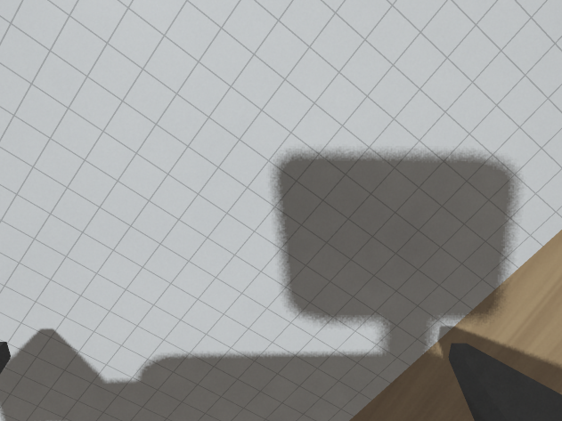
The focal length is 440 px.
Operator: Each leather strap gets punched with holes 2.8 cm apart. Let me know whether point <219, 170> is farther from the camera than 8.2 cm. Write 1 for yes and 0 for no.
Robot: 1
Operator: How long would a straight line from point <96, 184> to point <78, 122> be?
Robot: Estimated: 1.5 cm.
